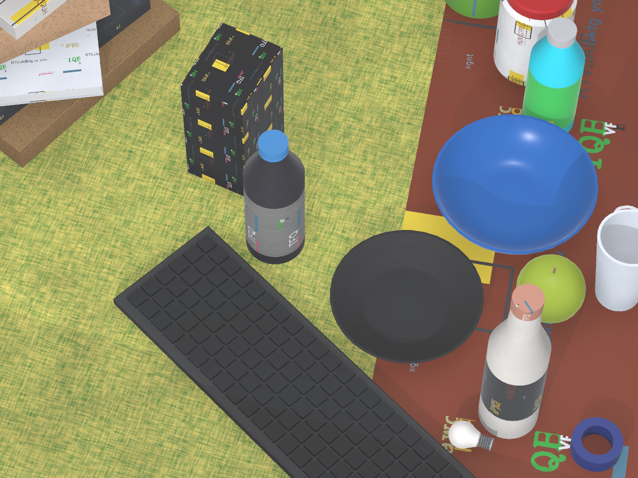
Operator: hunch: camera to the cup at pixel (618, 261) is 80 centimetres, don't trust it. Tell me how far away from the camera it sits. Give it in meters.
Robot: 2.14 meters.
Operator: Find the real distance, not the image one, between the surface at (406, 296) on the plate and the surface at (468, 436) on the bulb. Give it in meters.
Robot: 0.18 meters.
